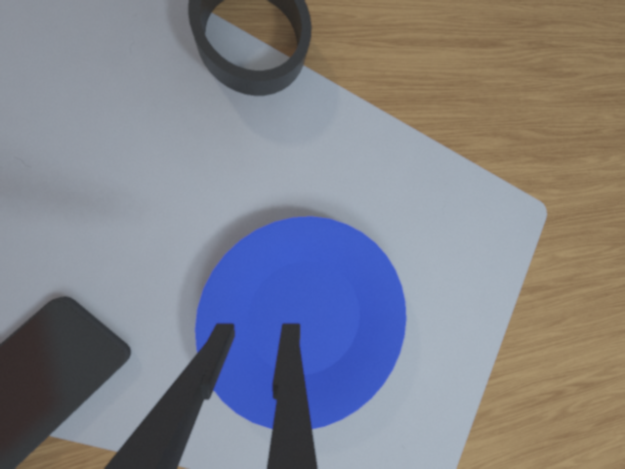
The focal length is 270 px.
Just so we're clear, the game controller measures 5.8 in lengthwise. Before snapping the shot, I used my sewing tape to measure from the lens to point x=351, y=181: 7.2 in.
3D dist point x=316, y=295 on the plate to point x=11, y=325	6.5 in
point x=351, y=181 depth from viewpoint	7.2 in
